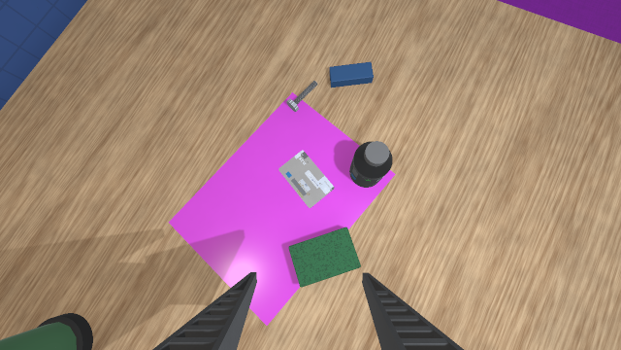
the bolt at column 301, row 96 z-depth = 45.7 centimetres
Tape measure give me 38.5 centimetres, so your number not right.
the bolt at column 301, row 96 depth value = 38.5 centimetres
